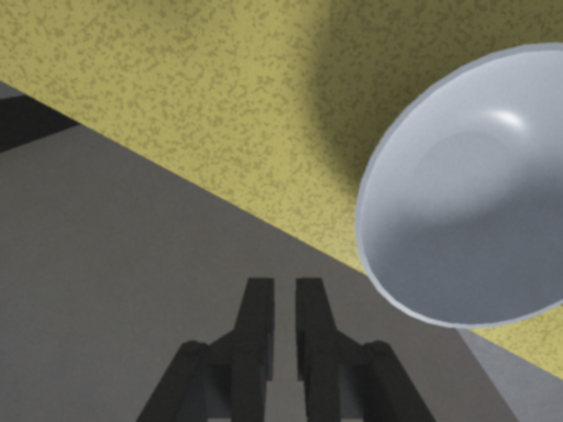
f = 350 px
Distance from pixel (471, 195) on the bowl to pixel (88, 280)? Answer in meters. 0.392 meters.
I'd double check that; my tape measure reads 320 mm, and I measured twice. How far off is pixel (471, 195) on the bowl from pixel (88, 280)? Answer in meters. 0.32 meters.
